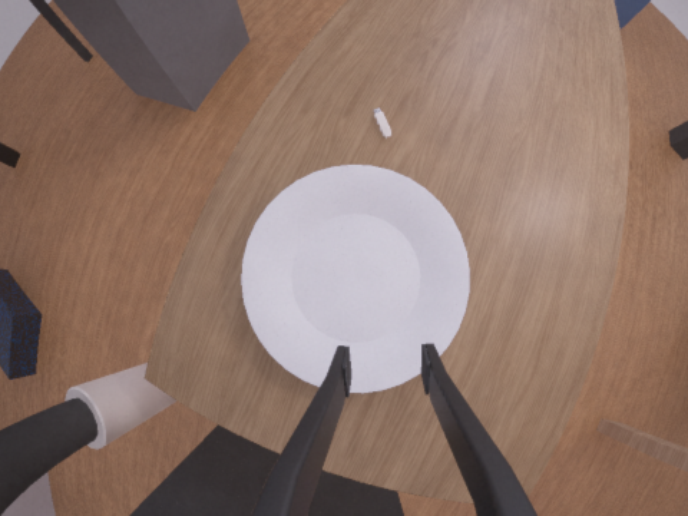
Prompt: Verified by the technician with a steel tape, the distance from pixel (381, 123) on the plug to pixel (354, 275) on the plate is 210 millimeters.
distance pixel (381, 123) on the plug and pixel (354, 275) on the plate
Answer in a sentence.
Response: The Euclidean distance from pixel (381, 123) on the plug to pixel (354, 275) on the plate measures 210 millimeters.

